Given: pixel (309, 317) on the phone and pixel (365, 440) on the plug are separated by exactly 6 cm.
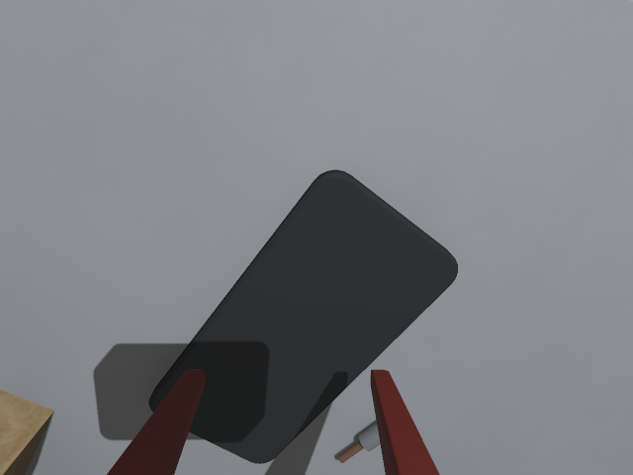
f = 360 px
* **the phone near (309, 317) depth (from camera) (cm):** 12
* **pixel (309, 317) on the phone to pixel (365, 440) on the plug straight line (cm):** 6
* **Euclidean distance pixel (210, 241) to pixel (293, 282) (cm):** 3
